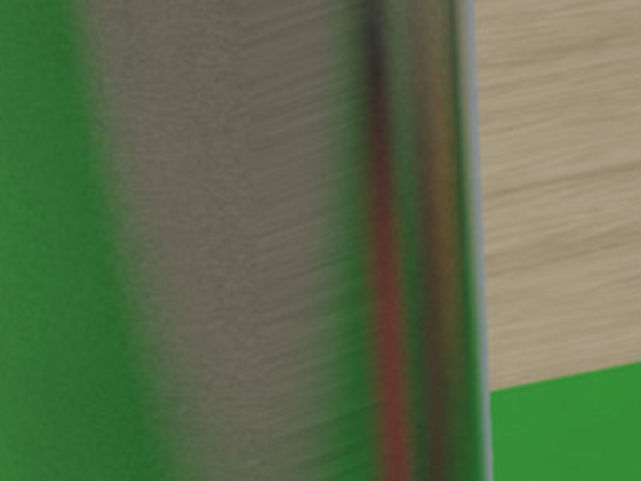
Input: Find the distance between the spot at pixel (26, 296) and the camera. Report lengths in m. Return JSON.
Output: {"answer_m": 0.708}
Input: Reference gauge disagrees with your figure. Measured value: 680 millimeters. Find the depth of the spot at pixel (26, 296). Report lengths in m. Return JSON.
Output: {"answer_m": 0.68}
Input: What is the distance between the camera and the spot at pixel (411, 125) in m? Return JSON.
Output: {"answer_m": 0.672}
